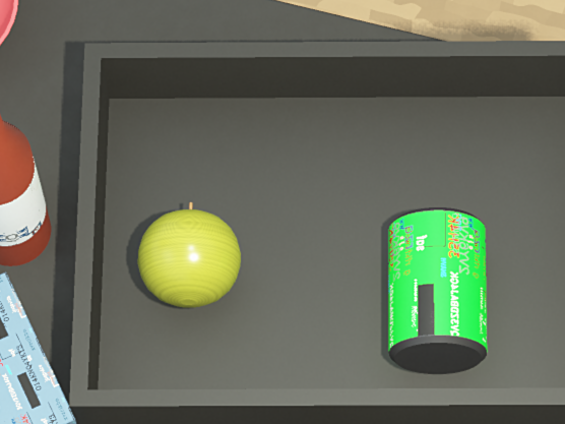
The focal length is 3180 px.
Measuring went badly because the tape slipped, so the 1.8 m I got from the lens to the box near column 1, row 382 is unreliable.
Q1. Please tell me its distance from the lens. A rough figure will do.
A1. I'd estimate 2.4 m.

